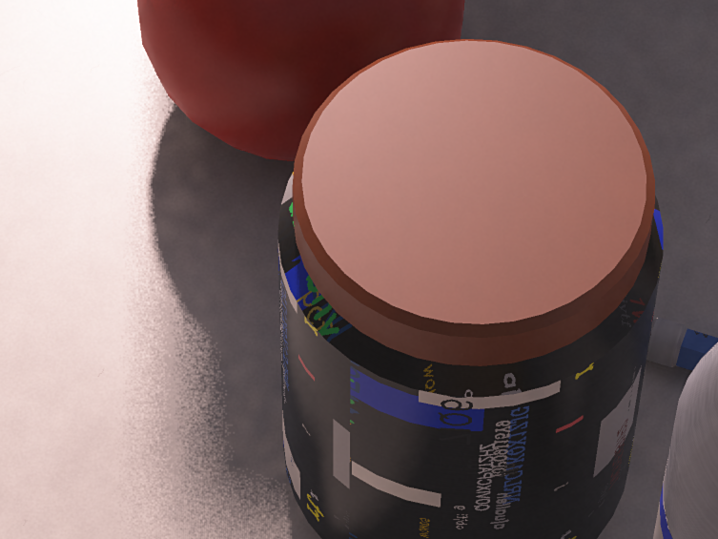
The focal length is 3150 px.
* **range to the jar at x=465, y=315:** 63.9 centimetres
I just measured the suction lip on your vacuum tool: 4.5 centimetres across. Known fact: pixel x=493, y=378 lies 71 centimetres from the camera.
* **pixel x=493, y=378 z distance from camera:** 71 centimetres
